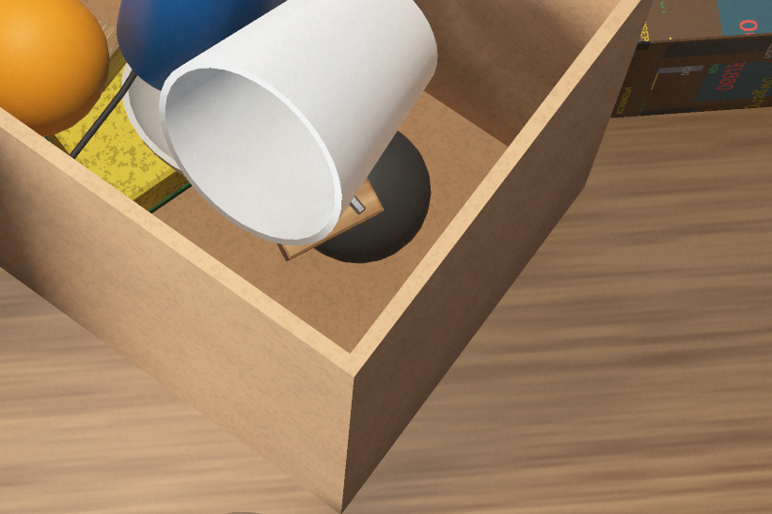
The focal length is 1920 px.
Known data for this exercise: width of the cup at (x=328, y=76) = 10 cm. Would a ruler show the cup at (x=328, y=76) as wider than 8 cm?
Yep

